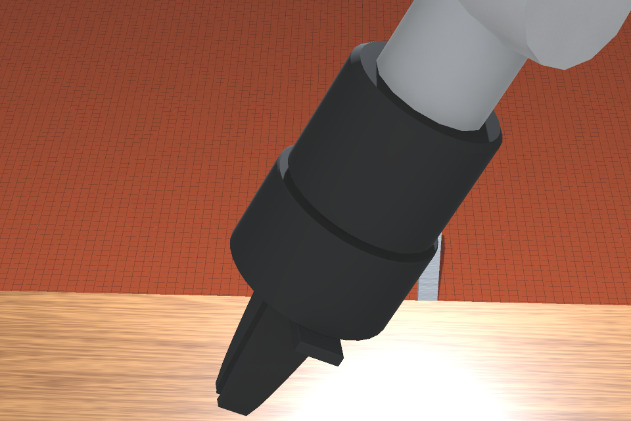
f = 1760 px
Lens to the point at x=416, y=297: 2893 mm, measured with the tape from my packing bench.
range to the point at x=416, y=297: 2893 mm
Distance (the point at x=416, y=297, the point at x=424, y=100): 2191 mm
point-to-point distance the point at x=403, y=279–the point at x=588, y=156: 2570 mm
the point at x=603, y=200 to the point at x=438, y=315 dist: 1687 mm
